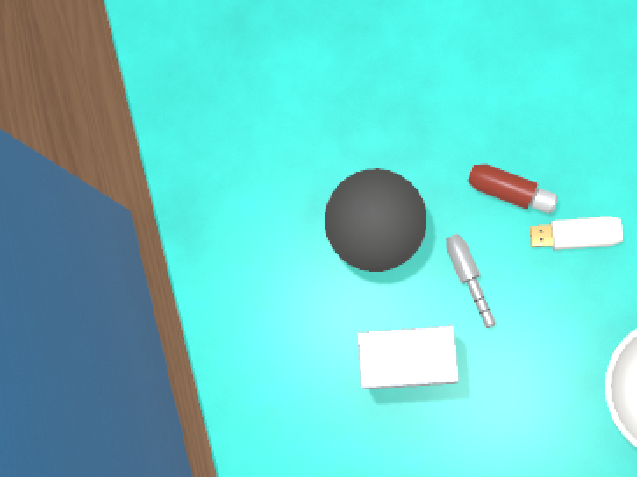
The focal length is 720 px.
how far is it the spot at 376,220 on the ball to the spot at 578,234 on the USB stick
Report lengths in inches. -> 4.8 inches
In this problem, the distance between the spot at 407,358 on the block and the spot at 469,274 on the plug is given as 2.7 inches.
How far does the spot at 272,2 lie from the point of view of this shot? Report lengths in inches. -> 18.8 inches
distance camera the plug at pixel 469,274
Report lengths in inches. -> 16.1 inches
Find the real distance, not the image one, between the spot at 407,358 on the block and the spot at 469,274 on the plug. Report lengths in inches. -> 2.7 inches
